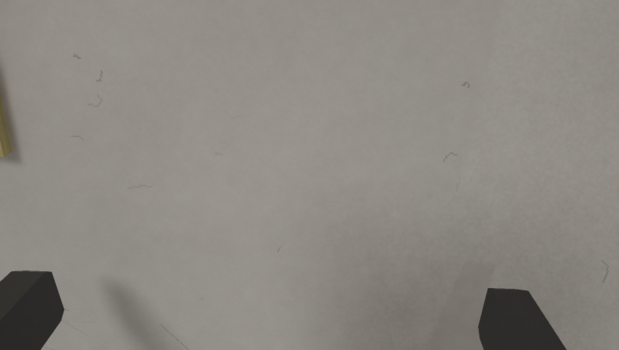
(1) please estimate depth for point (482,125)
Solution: Maybe 70 millimeters.
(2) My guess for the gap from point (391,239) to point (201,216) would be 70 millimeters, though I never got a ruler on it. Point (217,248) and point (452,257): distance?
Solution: roughly 46 millimeters
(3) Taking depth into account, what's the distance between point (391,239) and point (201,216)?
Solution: About 37 millimeters, straight-line.
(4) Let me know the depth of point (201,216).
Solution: 84 millimeters from the camera.
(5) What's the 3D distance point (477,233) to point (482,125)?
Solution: About 22 millimeters apart.
